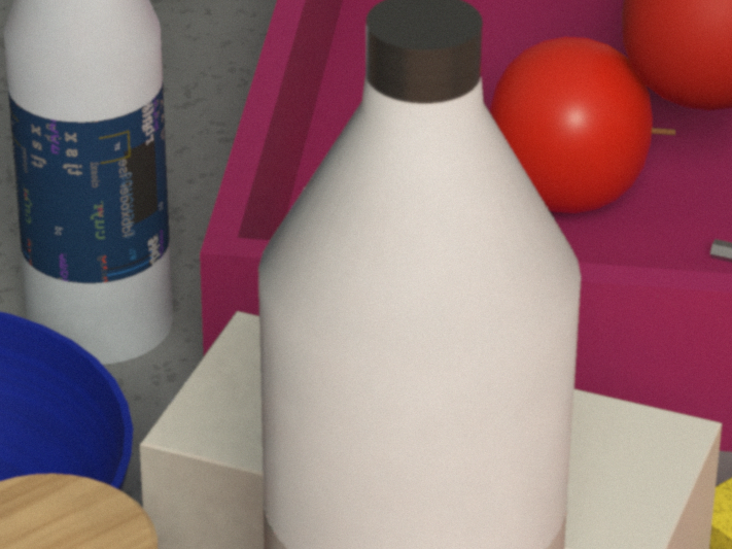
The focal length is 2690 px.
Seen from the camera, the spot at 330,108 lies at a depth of 1246 millimetres.
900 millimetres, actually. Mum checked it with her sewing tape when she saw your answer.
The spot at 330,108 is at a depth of 900 millimetres.
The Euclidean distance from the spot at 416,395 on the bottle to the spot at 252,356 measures 164 millimetres.
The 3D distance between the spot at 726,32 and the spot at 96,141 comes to 192 millimetres.
